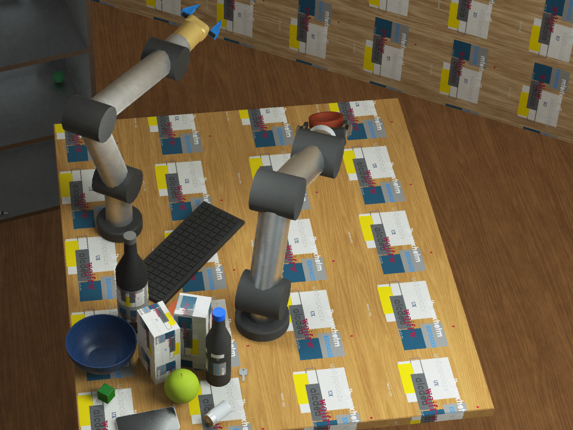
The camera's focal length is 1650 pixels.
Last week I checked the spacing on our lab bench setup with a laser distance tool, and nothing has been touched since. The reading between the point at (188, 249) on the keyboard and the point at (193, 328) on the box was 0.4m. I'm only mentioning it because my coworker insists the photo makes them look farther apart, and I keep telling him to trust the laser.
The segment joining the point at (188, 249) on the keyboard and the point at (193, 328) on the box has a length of 0.4m.
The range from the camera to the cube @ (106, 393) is 3.9m.
